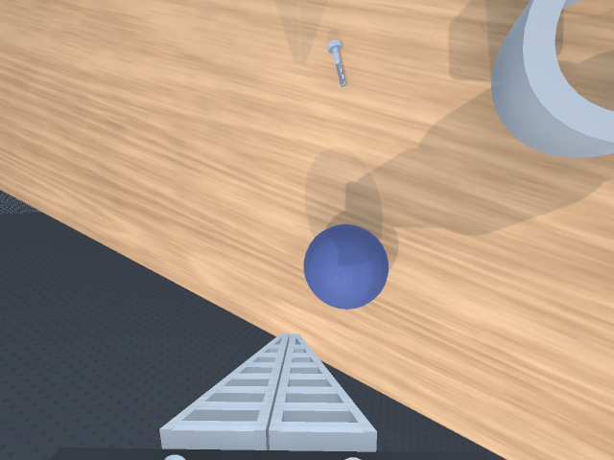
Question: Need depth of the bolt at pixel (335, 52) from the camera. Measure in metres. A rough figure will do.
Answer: 0.2 metres

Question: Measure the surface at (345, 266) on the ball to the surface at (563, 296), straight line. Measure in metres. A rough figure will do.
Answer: 0.14 metres

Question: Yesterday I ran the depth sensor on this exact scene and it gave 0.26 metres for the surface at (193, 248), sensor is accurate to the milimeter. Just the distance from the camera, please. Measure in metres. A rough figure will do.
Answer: 0.26 metres

